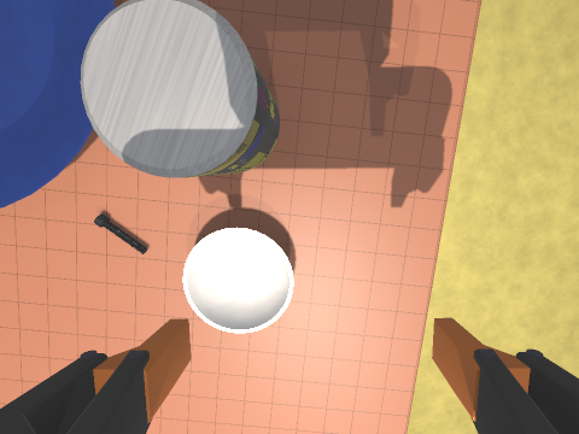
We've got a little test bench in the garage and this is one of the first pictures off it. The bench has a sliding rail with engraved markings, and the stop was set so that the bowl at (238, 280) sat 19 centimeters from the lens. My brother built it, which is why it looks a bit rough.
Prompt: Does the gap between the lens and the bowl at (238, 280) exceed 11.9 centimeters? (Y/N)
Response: Y

